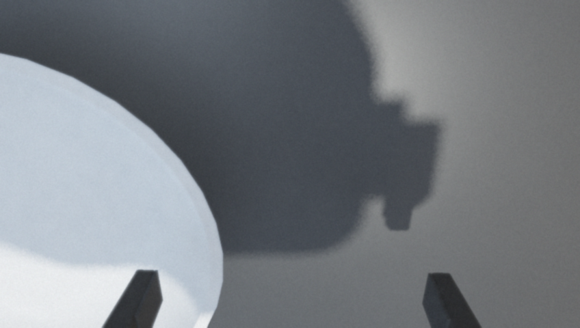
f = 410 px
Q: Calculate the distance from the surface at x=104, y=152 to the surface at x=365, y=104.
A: Somewhere around 68 mm.
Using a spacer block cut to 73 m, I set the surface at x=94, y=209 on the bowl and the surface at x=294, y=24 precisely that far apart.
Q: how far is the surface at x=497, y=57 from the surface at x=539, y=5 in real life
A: Approximately 14 mm.
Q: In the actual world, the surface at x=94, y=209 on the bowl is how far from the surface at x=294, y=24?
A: It looks closer to 73 mm, so I'd double-check that 73 m.
